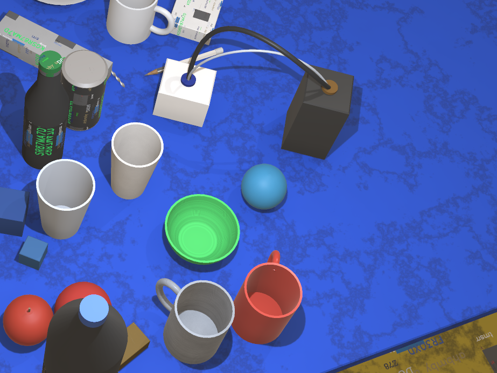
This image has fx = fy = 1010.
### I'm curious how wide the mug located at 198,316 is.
9 cm

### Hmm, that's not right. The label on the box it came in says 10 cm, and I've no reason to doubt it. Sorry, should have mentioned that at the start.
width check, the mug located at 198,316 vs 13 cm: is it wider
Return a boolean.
false

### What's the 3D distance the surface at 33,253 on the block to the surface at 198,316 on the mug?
28 cm

